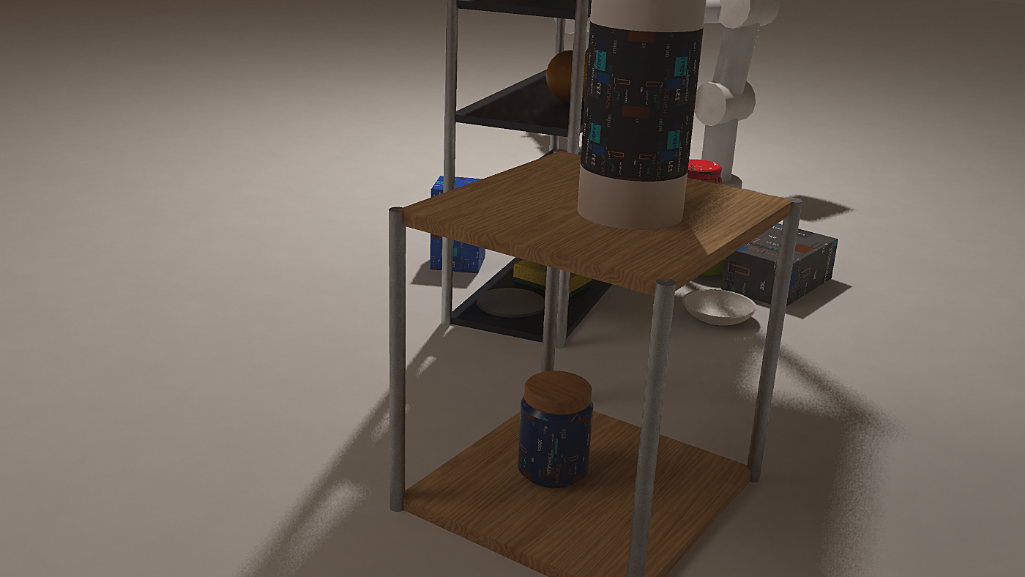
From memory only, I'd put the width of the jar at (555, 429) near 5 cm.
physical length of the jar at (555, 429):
11 cm
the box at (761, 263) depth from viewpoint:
144 cm
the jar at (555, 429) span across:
7 cm
